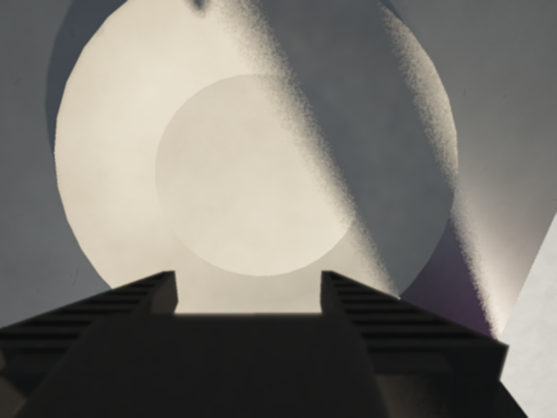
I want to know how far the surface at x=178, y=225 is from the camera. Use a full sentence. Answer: Relative to the camera, the surface at x=178, y=225 sits at a depth of 235 millimetres.
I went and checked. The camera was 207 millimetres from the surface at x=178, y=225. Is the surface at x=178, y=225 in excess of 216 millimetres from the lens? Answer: no
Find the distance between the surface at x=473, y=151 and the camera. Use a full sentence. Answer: The surface at x=473, y=151 is at a depth of 194 millimetres.
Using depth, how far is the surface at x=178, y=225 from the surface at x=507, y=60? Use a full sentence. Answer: The straight-line distance between the surface at x=178, y=225 and the surface at x=507, y=60 is 210 millimetres.
